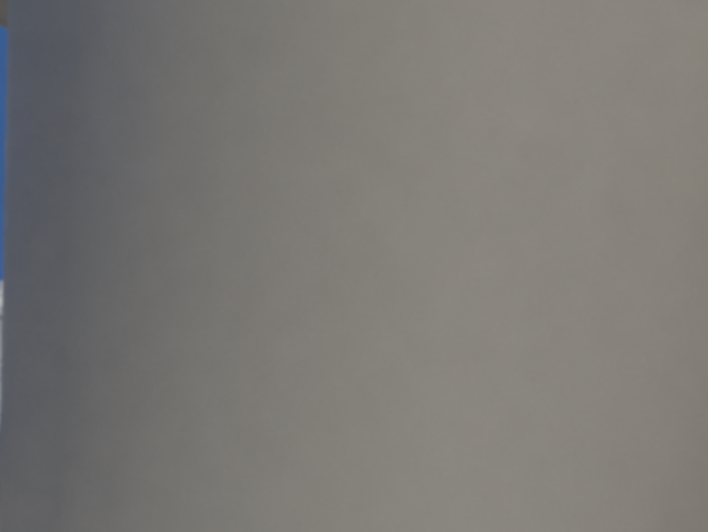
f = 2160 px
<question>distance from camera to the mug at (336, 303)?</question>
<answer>21.7 cm.</answer>
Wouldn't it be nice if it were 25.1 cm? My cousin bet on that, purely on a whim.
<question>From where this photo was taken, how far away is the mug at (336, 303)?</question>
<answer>21.7 cm.</answer>
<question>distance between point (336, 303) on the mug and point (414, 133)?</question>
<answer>1.9 cm.</answer>
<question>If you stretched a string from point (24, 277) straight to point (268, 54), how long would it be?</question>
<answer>4.7 cm.</answer>
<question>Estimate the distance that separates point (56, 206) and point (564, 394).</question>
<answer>5.8 cm.</answer>
